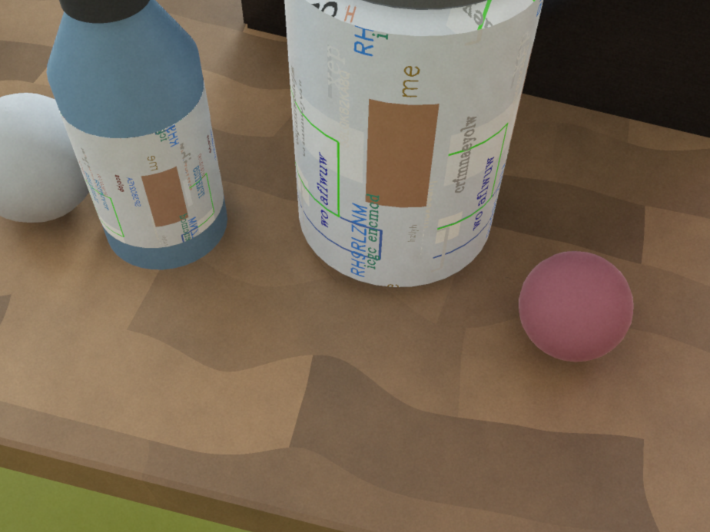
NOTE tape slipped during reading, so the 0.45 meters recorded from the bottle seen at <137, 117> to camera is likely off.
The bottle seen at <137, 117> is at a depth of 0.27 meters.
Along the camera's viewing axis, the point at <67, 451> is 0.284 meters out.
